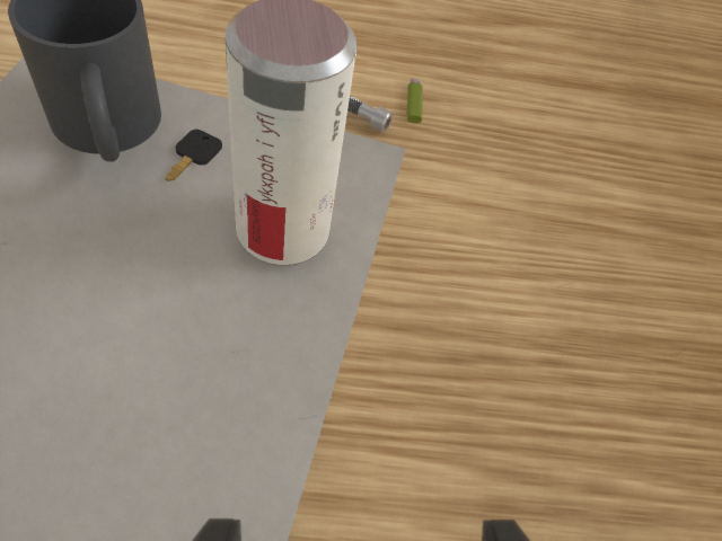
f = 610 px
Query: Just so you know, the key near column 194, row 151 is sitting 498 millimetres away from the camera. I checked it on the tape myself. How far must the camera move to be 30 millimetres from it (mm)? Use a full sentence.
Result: That comes to 468 millimetres.
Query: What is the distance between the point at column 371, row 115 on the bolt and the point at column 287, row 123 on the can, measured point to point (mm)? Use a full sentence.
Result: The segment joining the point at column 371, row 115 on the bolt and the point at column 287, row 123 on the can has a length of 217 millimetres.
